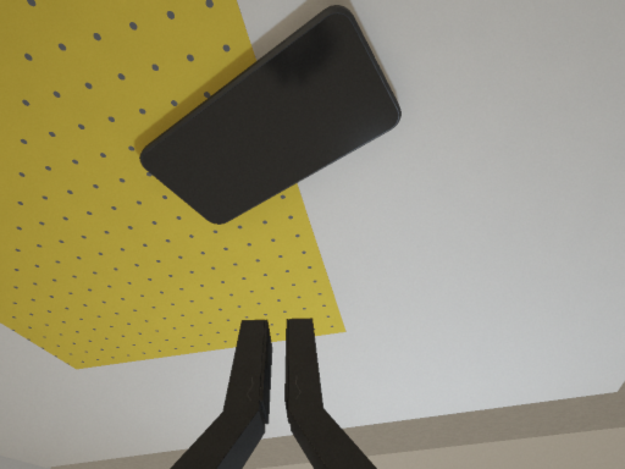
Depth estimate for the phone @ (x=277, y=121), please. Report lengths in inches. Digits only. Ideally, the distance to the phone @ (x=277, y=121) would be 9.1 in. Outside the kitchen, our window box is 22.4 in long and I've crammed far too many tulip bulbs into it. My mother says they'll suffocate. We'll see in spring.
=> 7.6
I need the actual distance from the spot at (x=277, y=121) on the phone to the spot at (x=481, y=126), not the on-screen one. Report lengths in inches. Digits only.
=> 4.7
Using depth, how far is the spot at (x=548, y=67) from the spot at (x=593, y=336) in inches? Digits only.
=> 13.2
